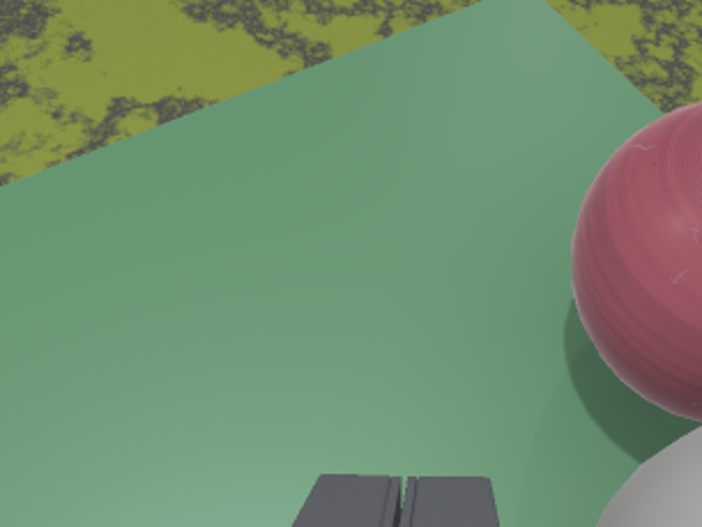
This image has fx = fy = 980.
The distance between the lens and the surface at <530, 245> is 0.206 m.
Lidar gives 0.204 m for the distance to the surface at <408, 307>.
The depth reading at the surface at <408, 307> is 0.204 m.
